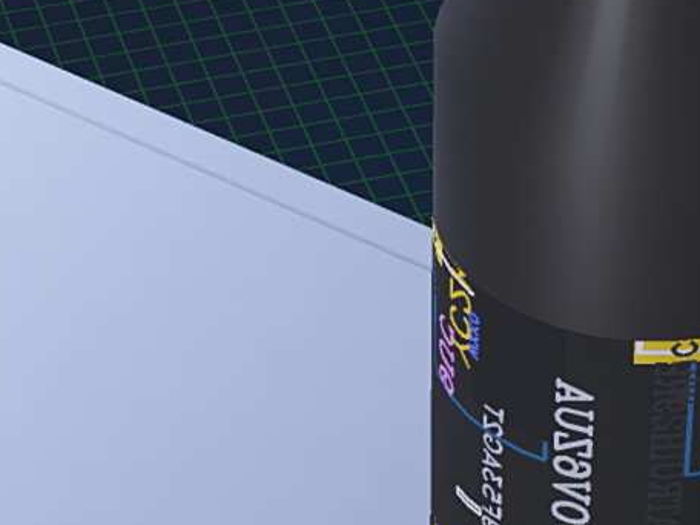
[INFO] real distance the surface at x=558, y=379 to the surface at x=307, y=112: 2.665 m
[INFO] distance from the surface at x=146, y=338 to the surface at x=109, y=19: 2.568 m
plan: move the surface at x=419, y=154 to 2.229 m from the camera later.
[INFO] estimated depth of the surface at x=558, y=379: 0.631 m
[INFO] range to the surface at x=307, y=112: 3.29 m
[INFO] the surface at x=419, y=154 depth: 3.24 m
